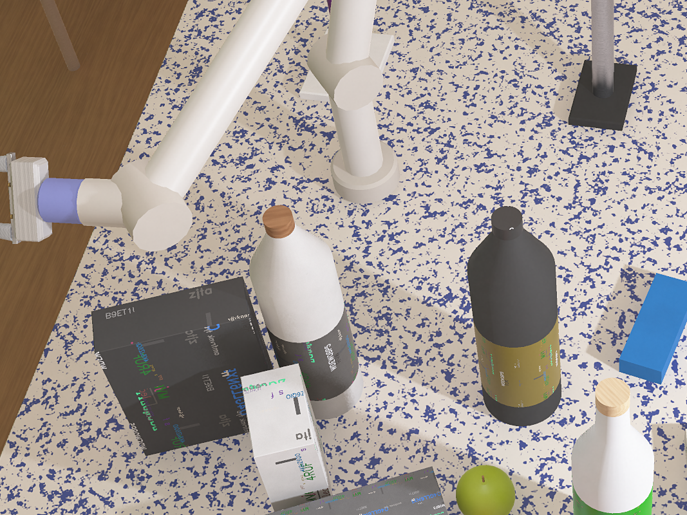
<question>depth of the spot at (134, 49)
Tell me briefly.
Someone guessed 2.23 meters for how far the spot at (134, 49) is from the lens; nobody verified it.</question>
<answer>3.18 meters from the camera.</answer>
